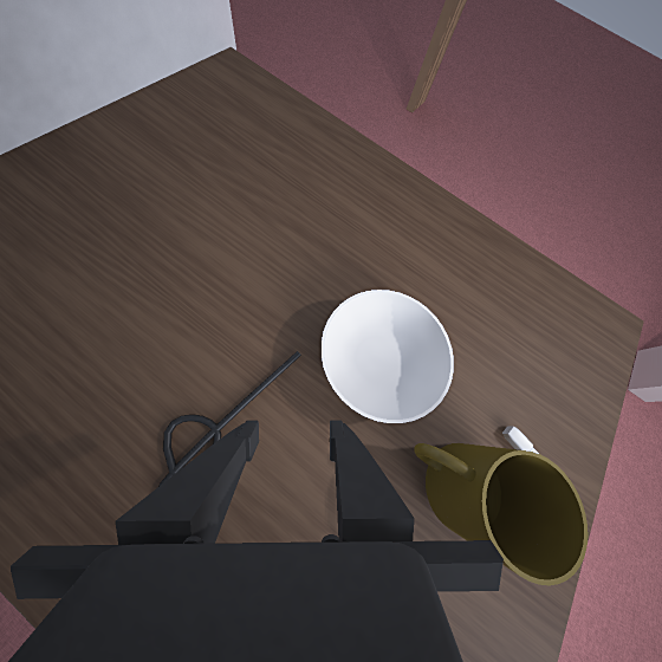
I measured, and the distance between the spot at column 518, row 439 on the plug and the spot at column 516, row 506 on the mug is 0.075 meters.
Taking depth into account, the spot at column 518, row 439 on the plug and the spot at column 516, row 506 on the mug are 0.075 meters apart.
